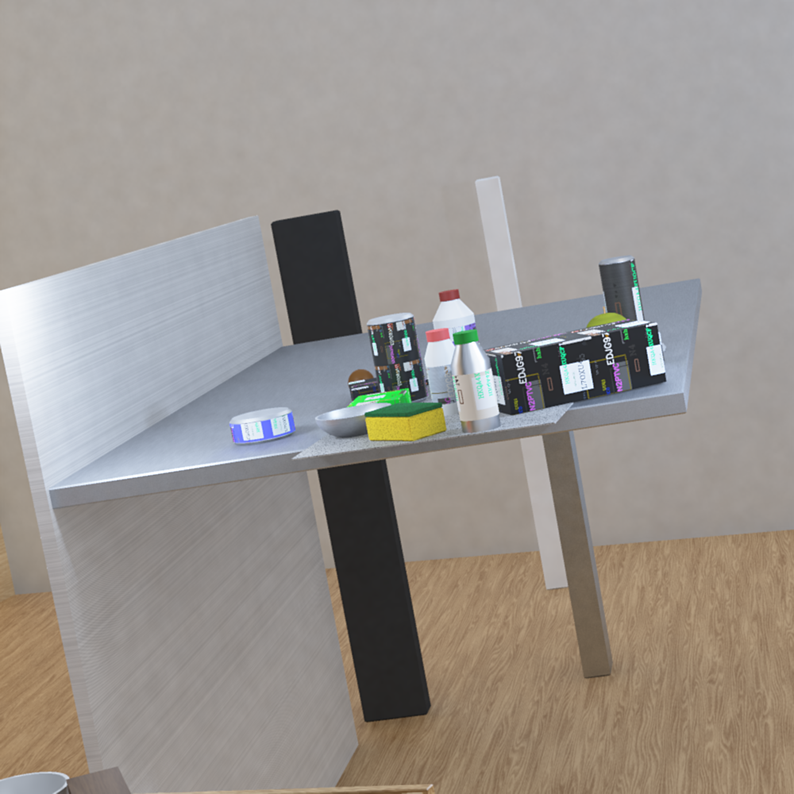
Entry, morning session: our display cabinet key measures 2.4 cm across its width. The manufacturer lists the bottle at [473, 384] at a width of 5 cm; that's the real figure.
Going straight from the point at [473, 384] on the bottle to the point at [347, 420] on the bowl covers 22 cm.
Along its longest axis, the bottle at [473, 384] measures 13 cm.
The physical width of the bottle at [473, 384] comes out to 5 cm.
